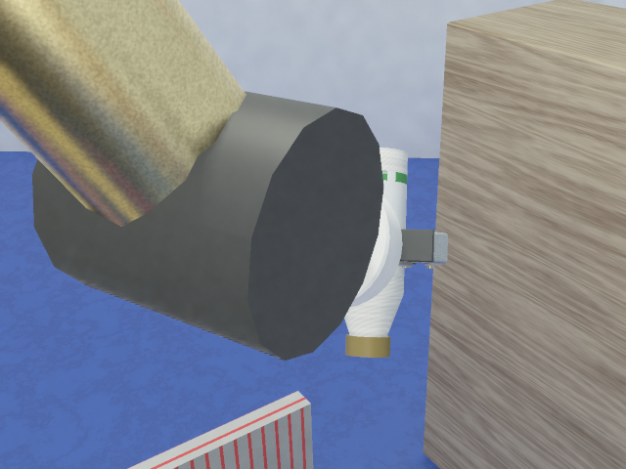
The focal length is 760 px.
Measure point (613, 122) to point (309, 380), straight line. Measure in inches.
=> 50
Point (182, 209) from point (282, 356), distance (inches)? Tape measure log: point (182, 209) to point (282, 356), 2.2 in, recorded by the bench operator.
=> 2.2
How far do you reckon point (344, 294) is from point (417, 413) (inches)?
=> 80.9
